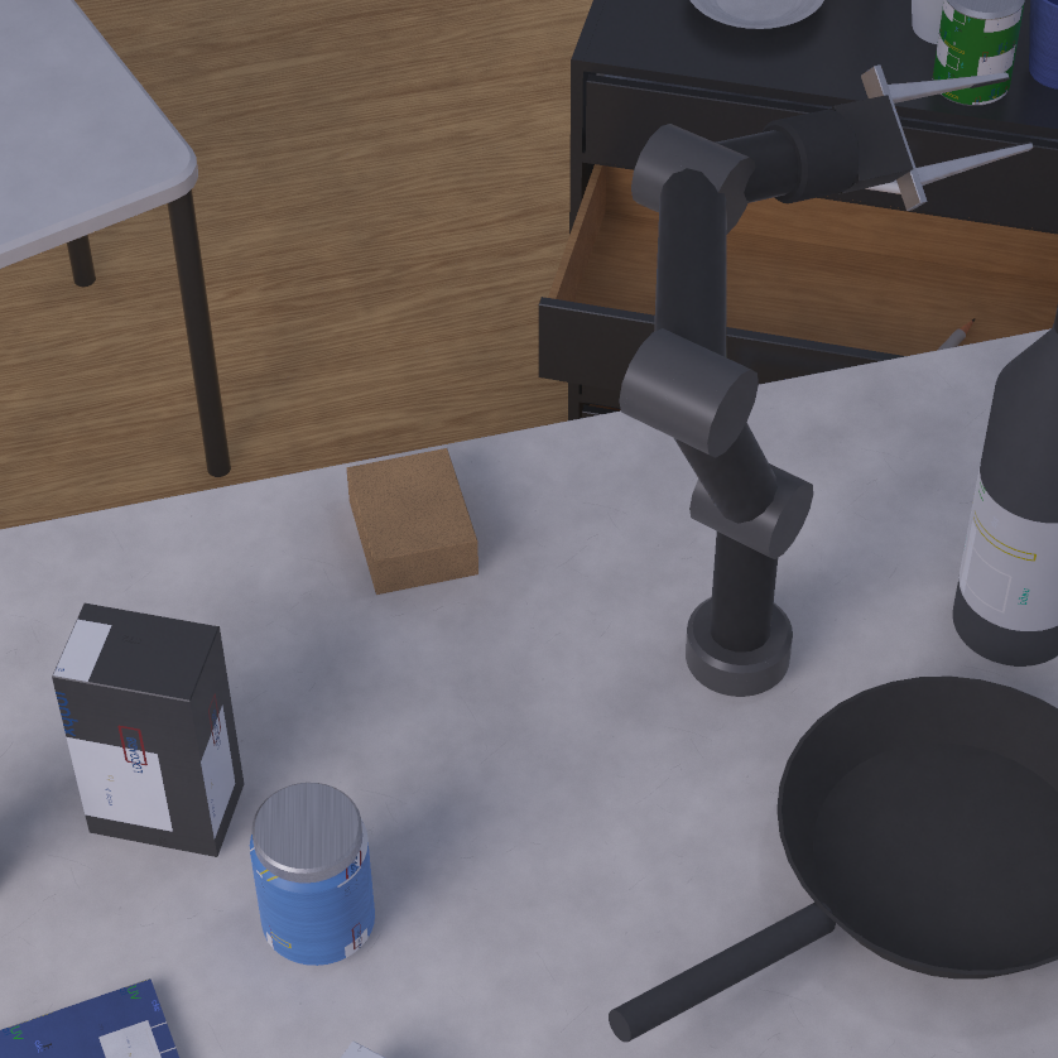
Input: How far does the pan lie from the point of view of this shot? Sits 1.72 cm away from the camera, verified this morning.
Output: I think there's been a mix-up: it looks like 1.72 metres, not 1.72 cm.
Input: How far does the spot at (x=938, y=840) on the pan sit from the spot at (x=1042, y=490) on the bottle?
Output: 0.25 metres.
